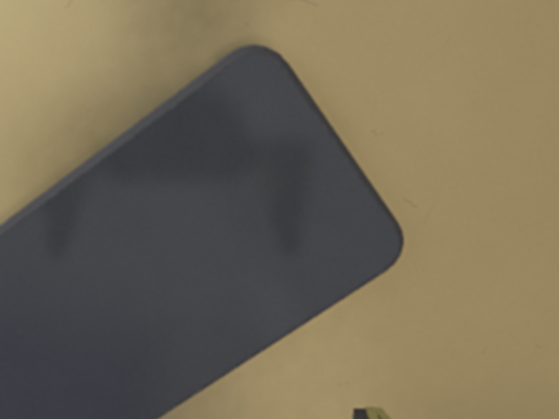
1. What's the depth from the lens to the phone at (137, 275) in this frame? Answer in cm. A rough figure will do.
17 cm.
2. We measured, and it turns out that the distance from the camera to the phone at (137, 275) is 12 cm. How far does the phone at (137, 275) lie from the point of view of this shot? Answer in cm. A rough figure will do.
12 cm.
